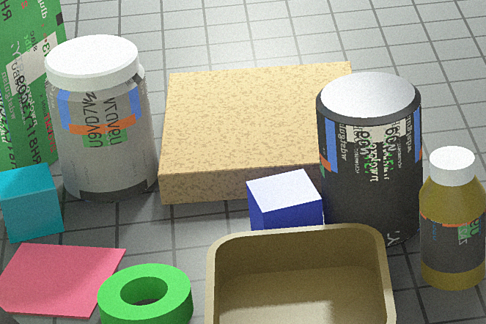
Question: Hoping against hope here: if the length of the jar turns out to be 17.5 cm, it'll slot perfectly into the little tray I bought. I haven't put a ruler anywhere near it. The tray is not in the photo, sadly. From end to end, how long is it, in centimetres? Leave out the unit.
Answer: 12.7

